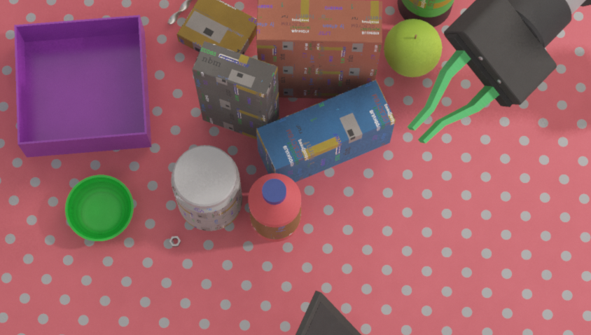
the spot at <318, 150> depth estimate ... 1.64 m
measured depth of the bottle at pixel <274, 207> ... 1.6 m
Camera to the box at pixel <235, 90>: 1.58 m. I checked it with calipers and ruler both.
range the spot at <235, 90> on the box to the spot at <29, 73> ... 0.35 m
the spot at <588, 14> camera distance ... 1.8 m
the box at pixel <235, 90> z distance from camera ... 1.58 m
